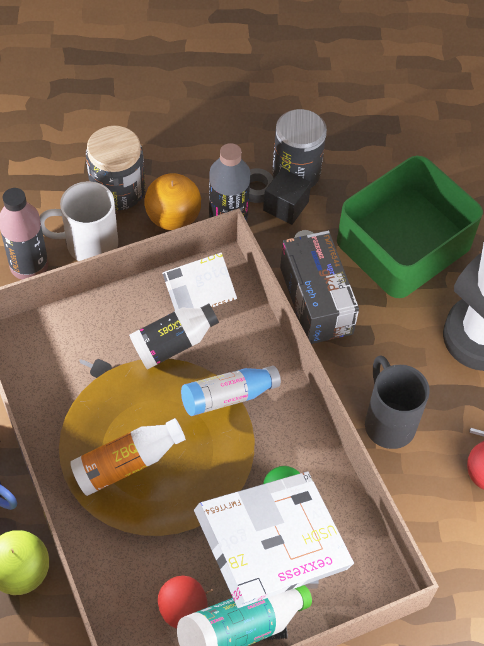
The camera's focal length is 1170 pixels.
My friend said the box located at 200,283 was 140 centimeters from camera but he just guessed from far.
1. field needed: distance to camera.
About 163 centimeters.
